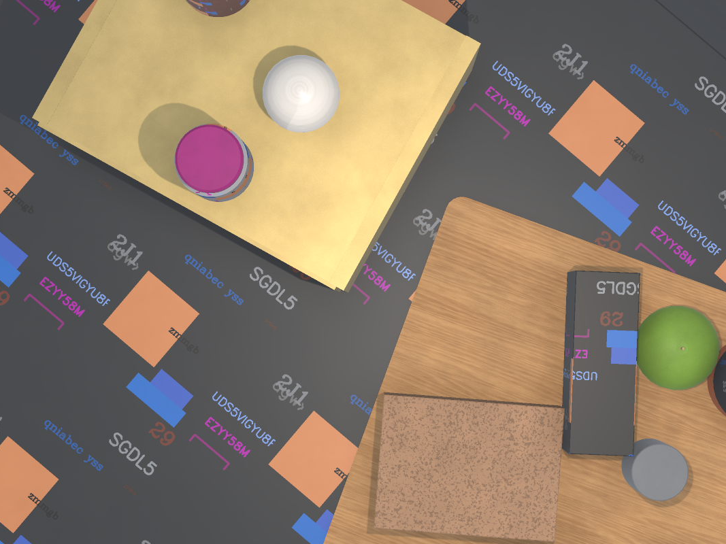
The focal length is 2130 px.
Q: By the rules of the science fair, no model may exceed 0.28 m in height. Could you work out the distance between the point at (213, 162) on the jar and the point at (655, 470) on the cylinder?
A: about 0.55 m
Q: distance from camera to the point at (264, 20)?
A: about 1.93 m
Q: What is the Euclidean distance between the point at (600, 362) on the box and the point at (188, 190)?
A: about 0.43 m
